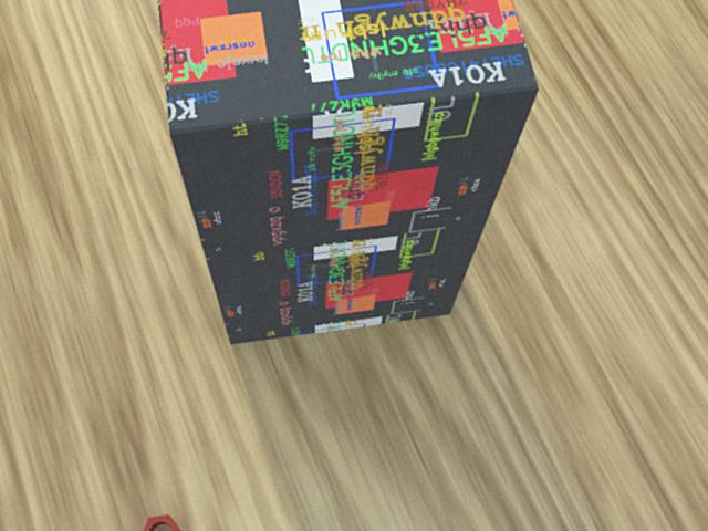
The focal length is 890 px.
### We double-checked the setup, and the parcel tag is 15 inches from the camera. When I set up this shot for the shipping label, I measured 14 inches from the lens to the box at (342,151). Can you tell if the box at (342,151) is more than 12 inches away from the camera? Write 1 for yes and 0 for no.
1

